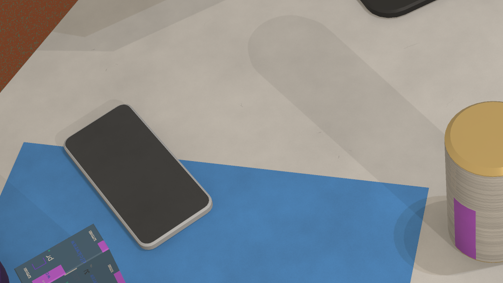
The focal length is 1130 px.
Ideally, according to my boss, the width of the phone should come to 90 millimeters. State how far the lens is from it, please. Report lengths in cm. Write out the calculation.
True size ≈ 7.3 cm
Edge pixels: (104, 201), (169, 150)
Size in the image = √((169 - 104)² + (201 - 150)²) = 83 px
Depth = focal length × true size / size in the image = 1130 × 7.3 / 83 = 99.4 cm
